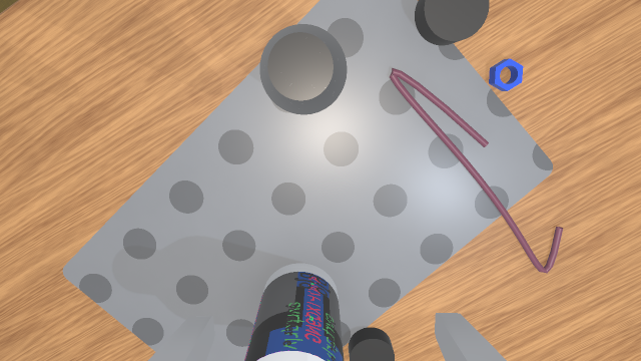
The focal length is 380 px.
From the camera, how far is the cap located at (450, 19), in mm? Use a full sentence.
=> In camera coordinates, the cap located at (450, 19) has a depth of 247 millimetres.
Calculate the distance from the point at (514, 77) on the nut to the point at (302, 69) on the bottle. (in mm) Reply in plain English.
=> Straight-line distance, the point at (514, 77) on the nut to the point at (302, 69) on the bottle: 179 millimetres.
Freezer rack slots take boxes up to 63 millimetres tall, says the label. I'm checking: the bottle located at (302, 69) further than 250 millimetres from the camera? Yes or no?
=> no
